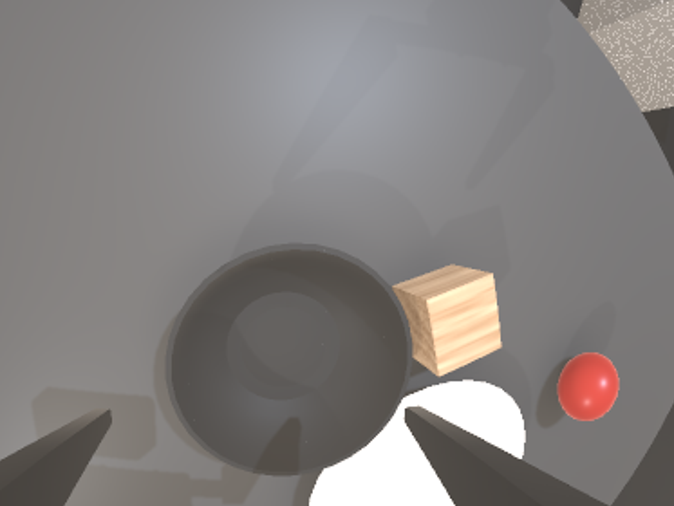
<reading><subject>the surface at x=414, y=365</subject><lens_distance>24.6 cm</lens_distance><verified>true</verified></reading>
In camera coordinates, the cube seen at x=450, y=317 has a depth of 19.7 cm.
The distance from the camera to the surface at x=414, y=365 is 24.6 cm.
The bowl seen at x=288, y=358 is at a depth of 21.7 cm.
